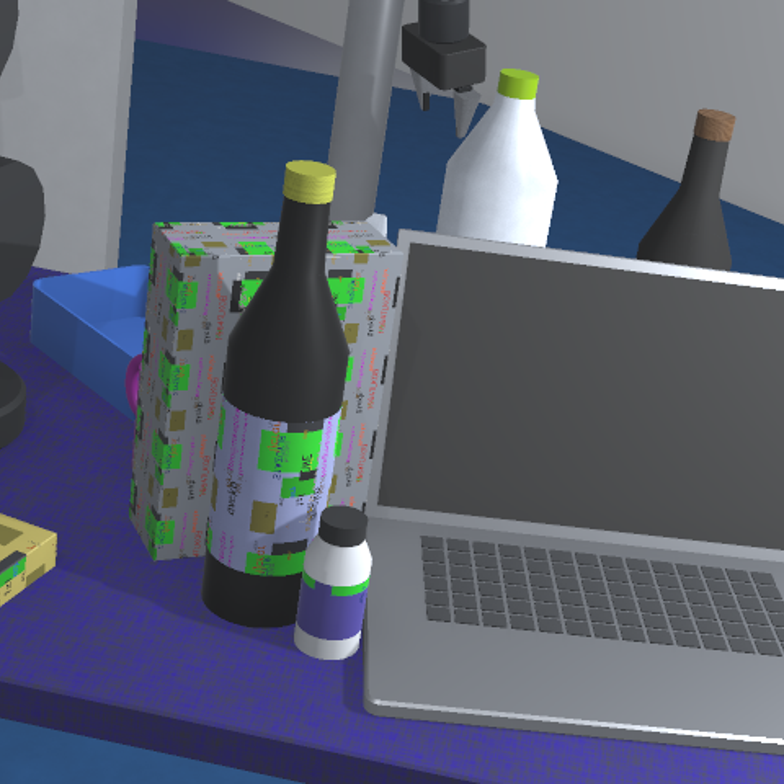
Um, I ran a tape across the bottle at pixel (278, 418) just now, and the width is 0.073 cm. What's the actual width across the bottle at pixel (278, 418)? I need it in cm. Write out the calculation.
0.073 cm can't be right, so I'll go by the picture.
Depth ≈ 100.3 cm
Endpoints: (225, 386), (341, 402)
Size in the image = √((341 - 225)² + (402 - 386)²) = 117 px
Focal length ≈ 1610 px
Physical size = depth × size in the image / focal length = 100.3 × 117 / 1610 = 7.3 cm
